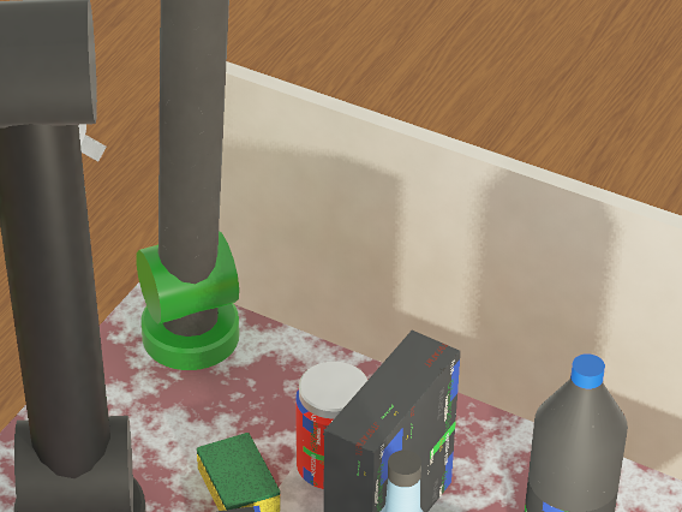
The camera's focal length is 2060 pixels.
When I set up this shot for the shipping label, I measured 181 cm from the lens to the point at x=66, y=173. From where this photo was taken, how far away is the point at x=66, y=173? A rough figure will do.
181 cm.
